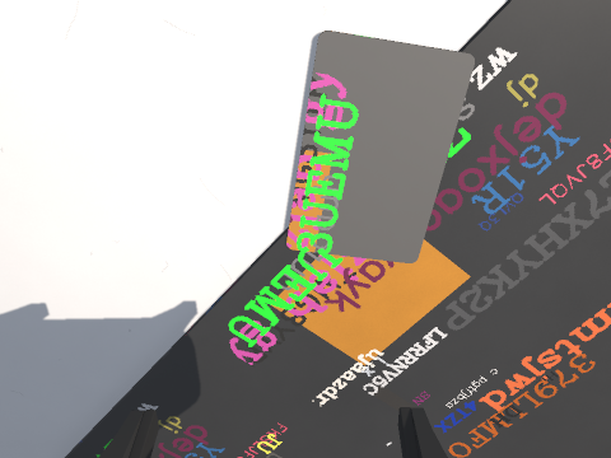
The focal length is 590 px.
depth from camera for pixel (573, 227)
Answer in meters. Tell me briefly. It's 0.234m away.
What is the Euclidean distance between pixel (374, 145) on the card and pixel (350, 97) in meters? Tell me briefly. About 0.02m, straight-line.
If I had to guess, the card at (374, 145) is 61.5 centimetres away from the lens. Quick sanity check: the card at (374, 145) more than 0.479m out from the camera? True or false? false
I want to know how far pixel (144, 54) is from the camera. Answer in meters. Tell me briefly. Approximately 0.201m.
